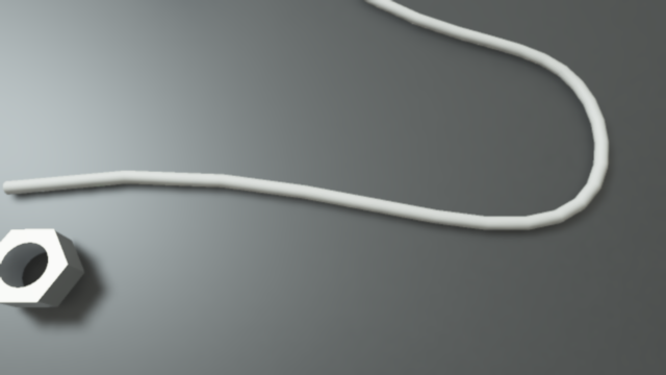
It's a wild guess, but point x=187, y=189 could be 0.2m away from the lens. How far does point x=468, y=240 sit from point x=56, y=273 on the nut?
0.194m
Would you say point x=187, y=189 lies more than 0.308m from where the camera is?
no
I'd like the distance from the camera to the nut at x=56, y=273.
0.196m
